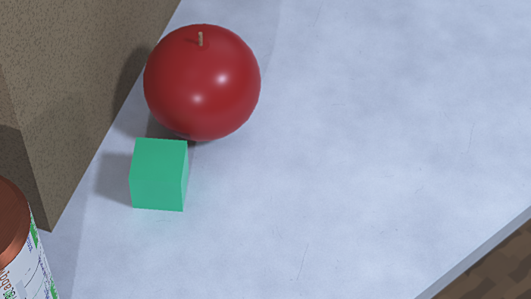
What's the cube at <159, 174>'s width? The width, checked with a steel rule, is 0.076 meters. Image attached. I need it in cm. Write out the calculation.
True size: about 7.6 cm (given)
There's nothing to calculate: the width is 7.6 cm.
